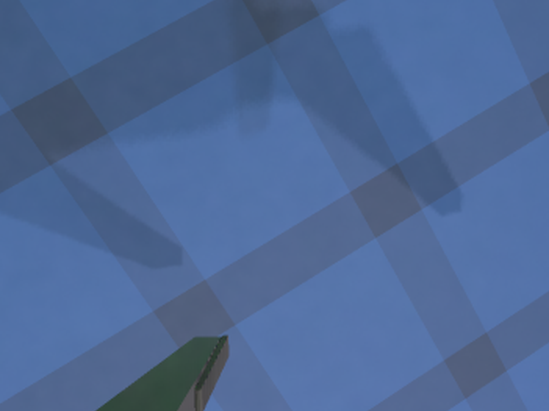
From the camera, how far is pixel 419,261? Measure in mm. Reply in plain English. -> Its depth is about 149 mm.
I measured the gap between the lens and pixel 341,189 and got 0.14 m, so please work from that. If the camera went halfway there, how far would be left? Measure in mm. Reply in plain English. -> It works out to 70 mm.
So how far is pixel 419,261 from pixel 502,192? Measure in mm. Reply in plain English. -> 26 mm
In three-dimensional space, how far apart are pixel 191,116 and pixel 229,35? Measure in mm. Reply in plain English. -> 19 mm
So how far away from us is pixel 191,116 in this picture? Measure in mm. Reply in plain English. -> The camera is 132 mm from pixel 191,116.
